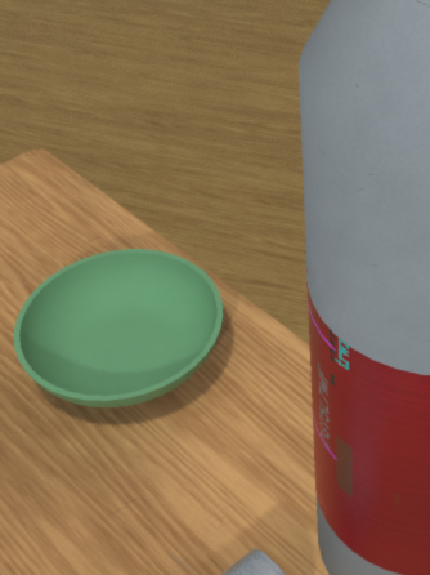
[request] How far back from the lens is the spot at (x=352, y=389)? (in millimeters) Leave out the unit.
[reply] 299
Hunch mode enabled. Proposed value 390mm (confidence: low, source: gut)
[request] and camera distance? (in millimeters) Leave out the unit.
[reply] 299
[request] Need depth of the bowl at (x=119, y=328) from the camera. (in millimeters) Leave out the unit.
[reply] 513
